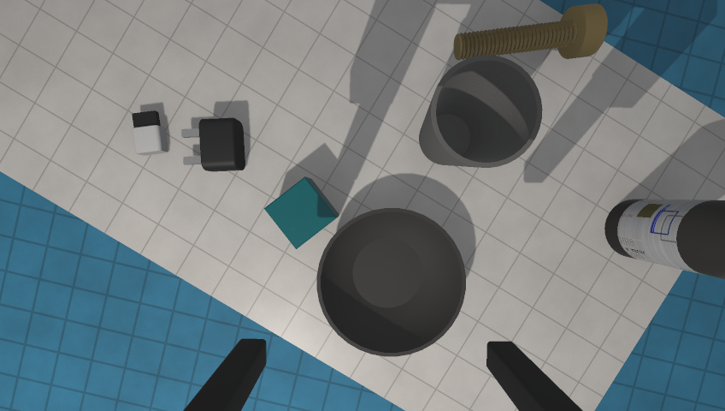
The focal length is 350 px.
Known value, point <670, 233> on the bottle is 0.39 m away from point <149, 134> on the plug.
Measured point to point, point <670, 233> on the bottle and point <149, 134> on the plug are 0.39 m apart.
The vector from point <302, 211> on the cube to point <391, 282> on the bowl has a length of 0.1 m.
